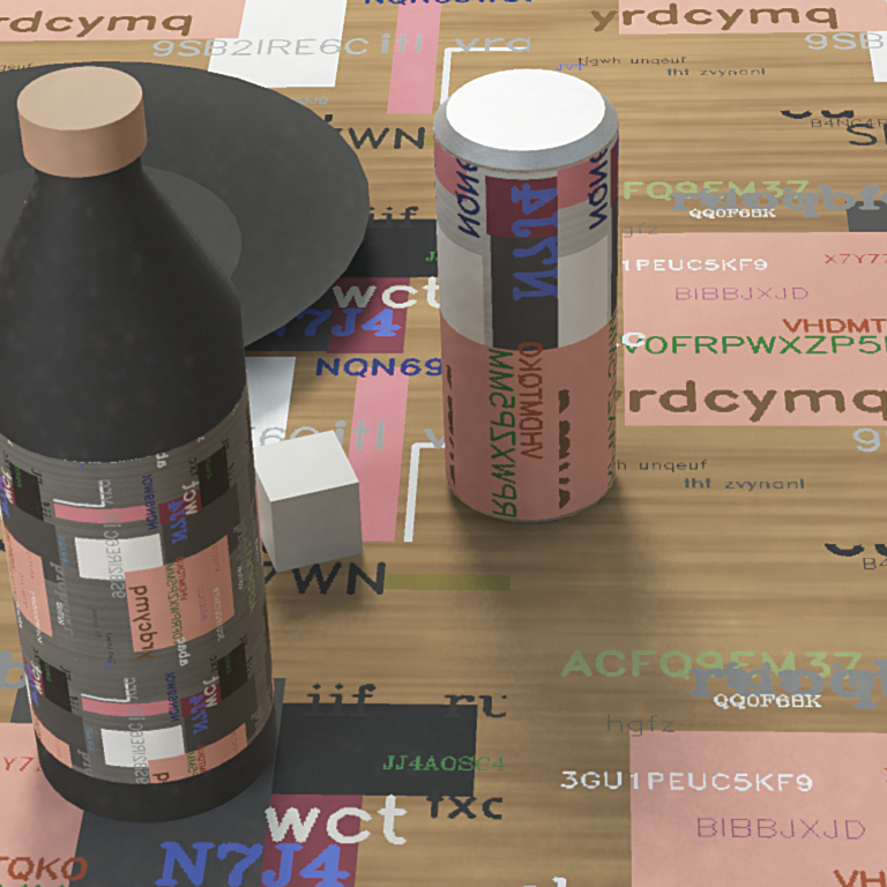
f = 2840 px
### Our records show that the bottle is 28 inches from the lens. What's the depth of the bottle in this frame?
28 inches

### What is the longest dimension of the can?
approximately 6 inches

